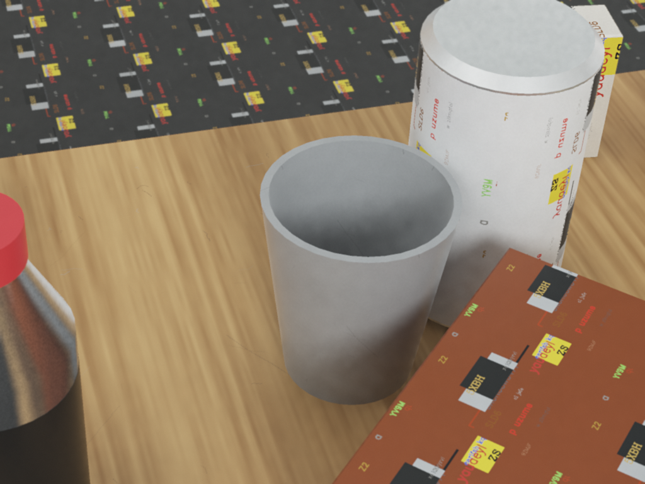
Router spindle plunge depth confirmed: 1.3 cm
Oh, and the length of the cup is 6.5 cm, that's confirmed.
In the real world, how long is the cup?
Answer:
6.5 cm
